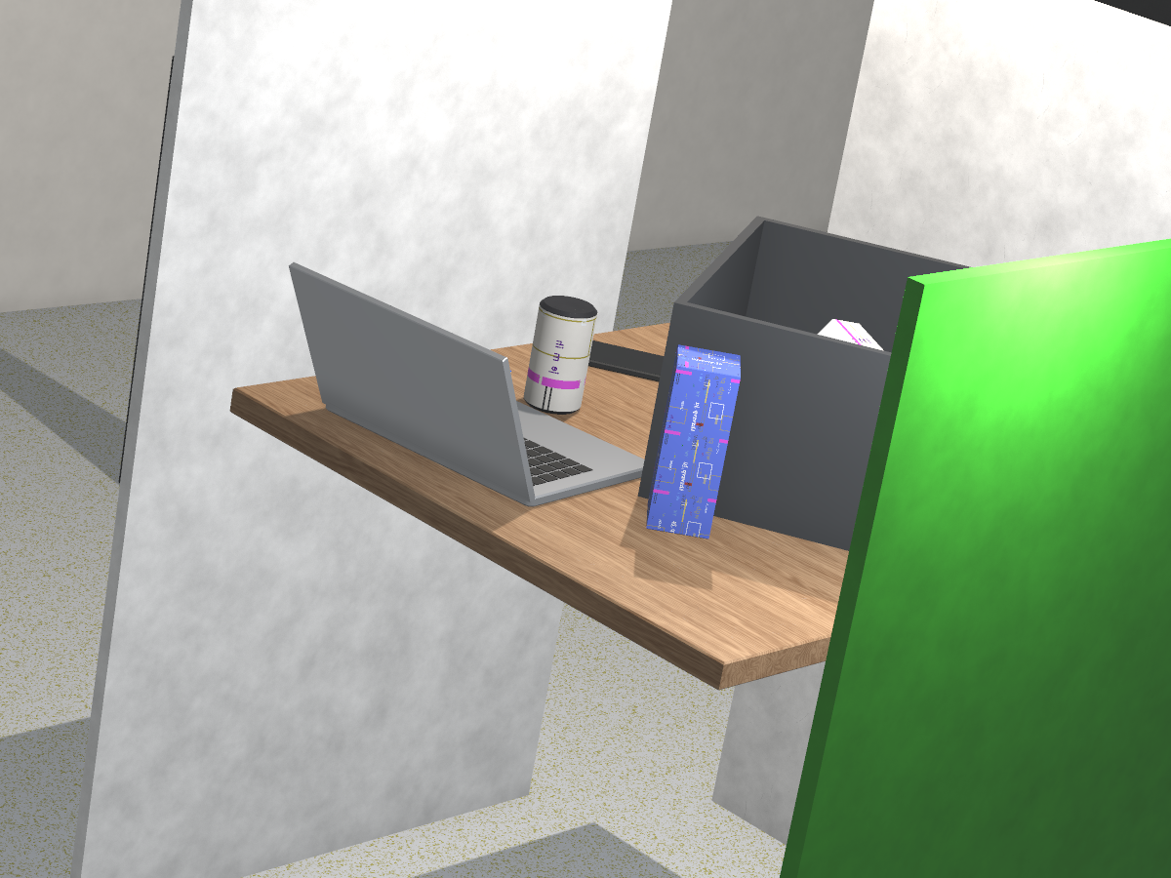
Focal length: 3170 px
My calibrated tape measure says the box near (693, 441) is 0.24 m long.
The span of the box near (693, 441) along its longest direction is 0.24 m.
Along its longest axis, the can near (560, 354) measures 0.17 m.
